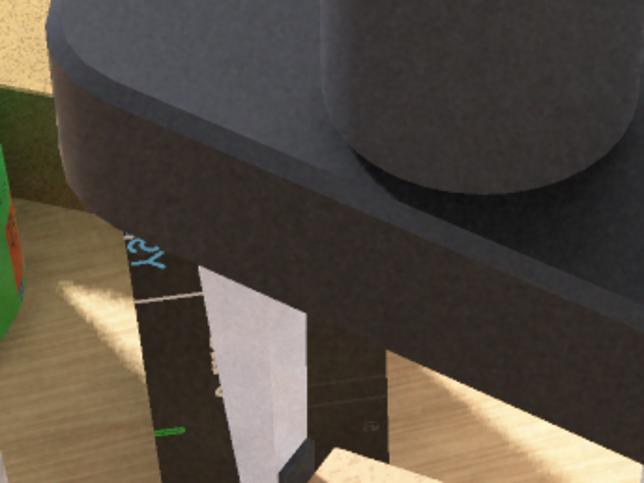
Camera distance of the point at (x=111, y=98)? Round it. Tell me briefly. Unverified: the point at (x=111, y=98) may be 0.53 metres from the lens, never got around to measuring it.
It's roughly 0.42 metres from the lens.
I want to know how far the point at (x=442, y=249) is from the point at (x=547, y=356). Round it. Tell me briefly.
I get 0.02 metres.
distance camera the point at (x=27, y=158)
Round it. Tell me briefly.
The depth is 0.79 metres.
